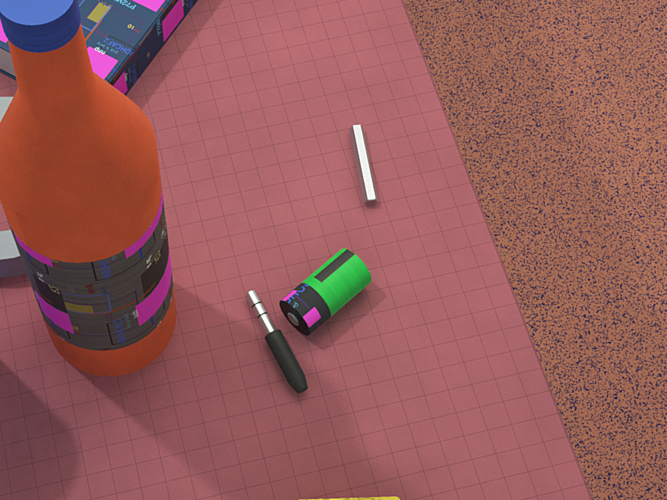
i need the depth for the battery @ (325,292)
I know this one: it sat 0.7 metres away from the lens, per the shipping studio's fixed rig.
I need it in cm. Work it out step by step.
Distance from the camera ≈ 70.0 cm (given)
No estimate is needed, so the answer is 70.0 cm.
